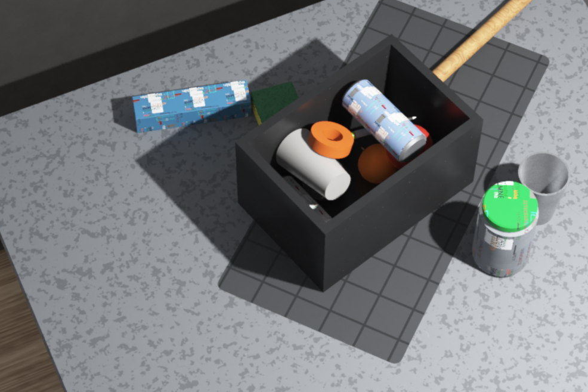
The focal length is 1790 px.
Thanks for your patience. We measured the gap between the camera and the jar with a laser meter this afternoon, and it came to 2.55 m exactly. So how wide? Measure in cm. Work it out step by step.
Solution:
Distance ~ 255.0 cm, as given
Edge pixels: (476, 223), (533, 234)
Span in pixels = sqrt((533 - 476)**2 + (234 - 223)**2) = 58 px
Physical span = distance * span in pixels / focal length = 255.0 * 58 / 1790 = 8.3 cm
